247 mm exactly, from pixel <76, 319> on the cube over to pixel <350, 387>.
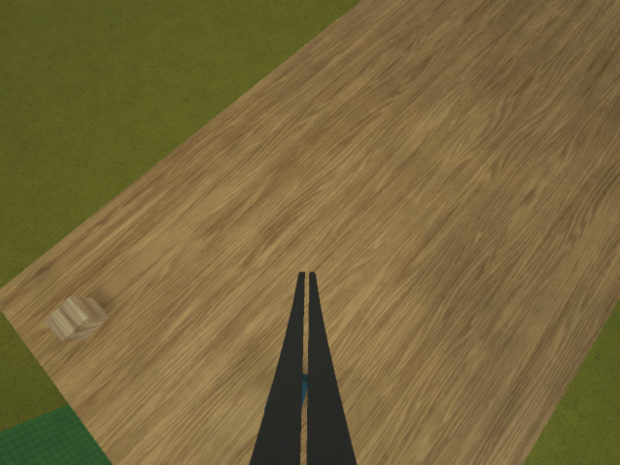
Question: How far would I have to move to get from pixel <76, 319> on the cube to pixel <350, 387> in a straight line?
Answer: 247 mm

